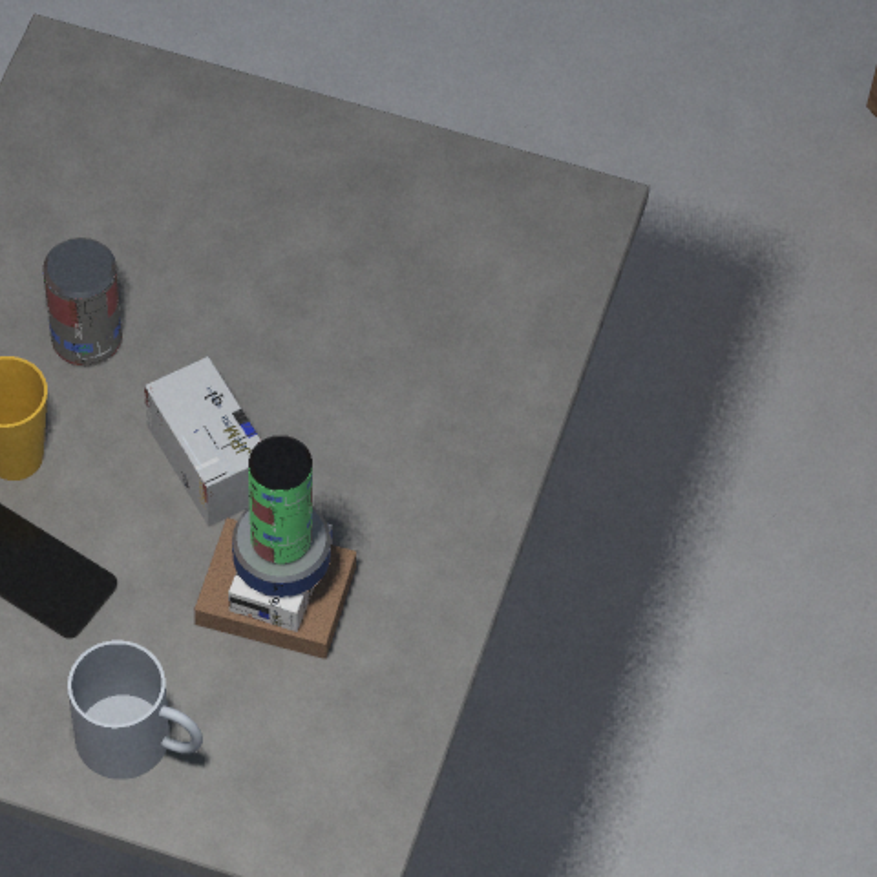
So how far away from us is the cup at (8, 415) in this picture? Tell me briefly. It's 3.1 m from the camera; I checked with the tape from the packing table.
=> It's 3.1 m away.
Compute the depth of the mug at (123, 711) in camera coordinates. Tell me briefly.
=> The depth is 2.97 m.
